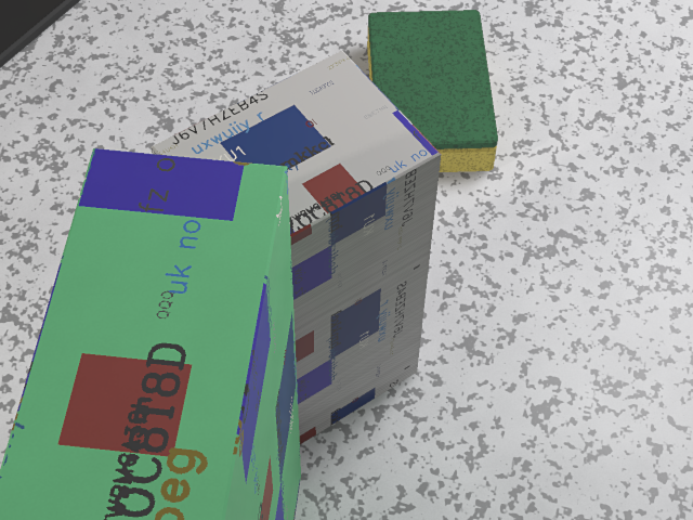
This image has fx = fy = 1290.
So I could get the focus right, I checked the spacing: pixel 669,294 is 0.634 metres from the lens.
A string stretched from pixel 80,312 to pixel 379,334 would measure 0.209 metres.
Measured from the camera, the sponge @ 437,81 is 0.677 metres away.
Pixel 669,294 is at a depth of 0.634 metres.
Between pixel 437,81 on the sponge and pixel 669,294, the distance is 0.162 metres.
